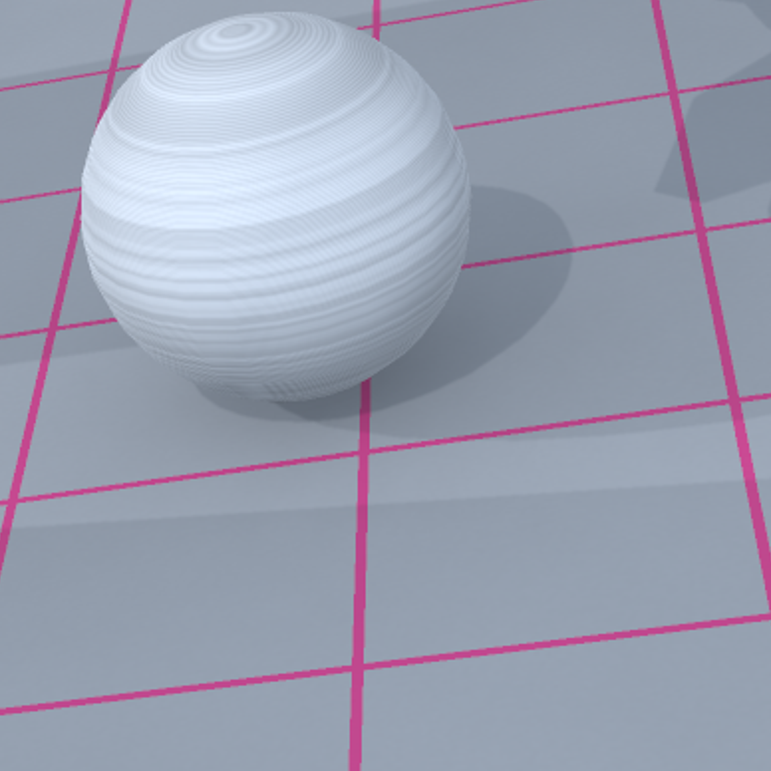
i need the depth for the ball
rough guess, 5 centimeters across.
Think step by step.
True span ≈ 3.8 cm
Endpoints: (82, 206), (469, 206)
Span in pixels = 469 − 82 = 387 px
Focal length ≈ 2830 px
Distance = focal length × true span ÷ span in pixels = 2830 × 3.8 ÷ 387 = 27.8 cm
